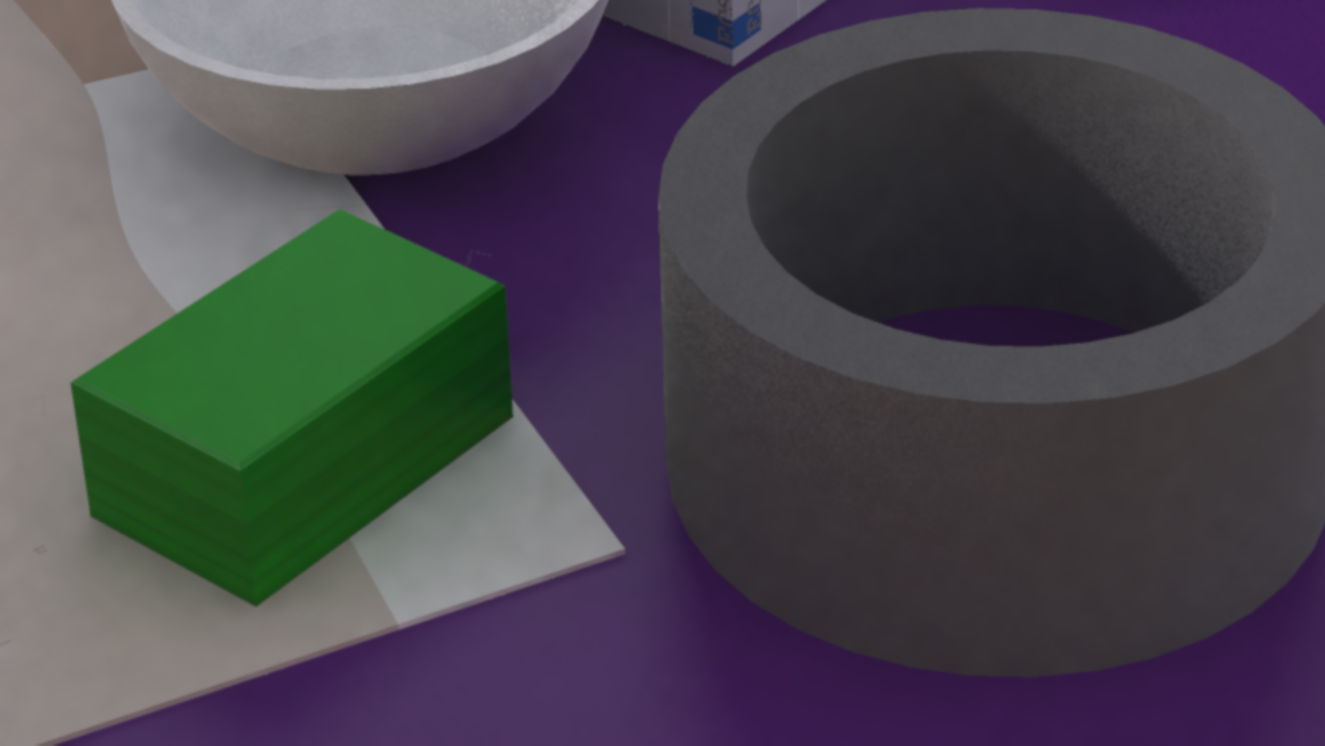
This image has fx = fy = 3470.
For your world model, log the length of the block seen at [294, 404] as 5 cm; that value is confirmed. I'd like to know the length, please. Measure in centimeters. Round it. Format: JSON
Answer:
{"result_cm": 5}
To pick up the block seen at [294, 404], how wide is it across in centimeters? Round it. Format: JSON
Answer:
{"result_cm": 3}
